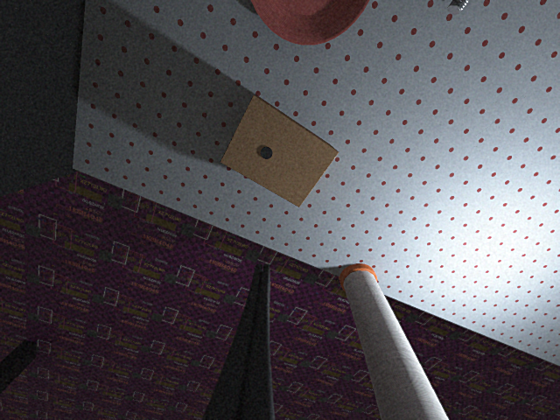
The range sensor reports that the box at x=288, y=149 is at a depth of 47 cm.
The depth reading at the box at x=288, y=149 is 47 cm.
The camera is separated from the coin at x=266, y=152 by 47 cm.
